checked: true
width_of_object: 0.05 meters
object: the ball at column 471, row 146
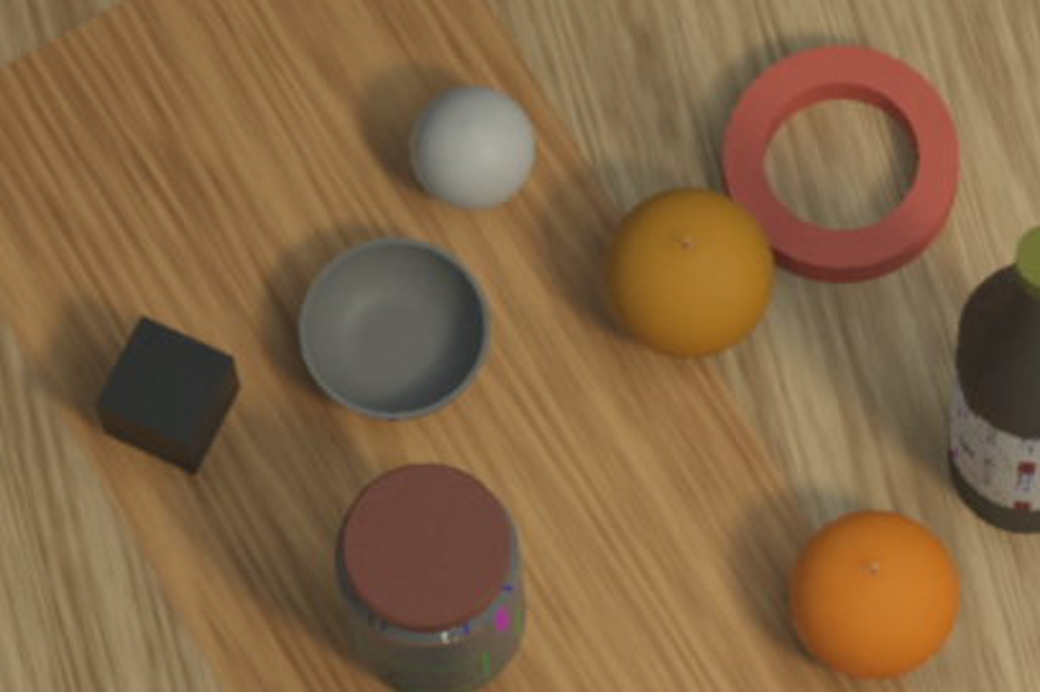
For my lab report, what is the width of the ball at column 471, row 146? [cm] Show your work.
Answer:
Physical span = 5.0 cm (from the question)
No estimate is needed, so the answer is 5.0 cm.
